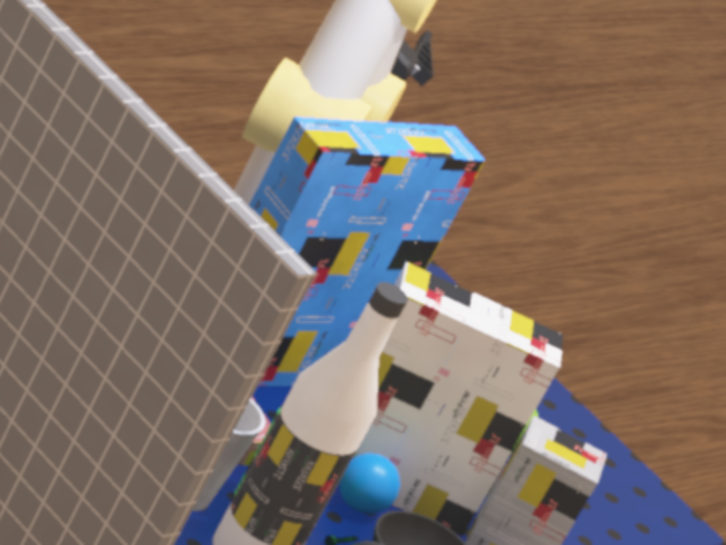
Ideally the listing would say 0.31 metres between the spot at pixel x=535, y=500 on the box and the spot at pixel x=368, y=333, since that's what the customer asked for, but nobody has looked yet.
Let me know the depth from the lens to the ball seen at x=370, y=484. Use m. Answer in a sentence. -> It's roughly 3.4 metres from the lens.
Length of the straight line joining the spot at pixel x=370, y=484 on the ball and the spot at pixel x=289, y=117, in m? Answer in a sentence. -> That's roughly 0.39 metres.
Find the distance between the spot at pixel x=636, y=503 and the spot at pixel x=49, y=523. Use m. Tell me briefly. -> Approximately 0.87 metres.
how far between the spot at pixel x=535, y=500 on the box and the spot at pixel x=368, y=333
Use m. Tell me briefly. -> approx 0.35 metres
